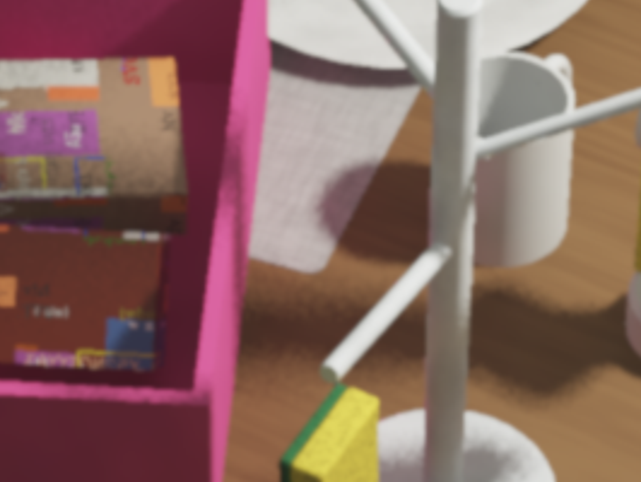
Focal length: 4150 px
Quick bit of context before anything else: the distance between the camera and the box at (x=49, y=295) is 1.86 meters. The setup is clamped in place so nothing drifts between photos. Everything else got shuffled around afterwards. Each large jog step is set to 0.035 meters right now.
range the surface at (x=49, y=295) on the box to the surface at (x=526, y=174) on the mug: 0.23 meters.
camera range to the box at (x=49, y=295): 1.86 meters.
